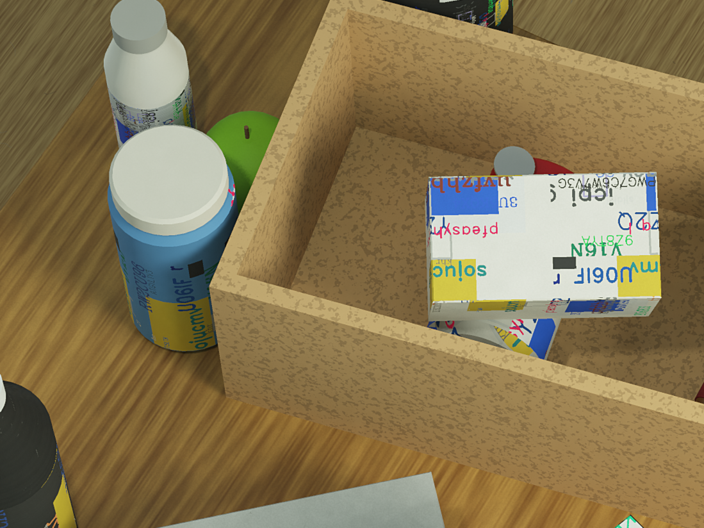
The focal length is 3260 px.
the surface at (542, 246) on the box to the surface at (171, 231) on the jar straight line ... 0.19m
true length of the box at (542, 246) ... 0.12m
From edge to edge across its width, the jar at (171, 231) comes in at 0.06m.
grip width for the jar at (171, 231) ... 0.06m
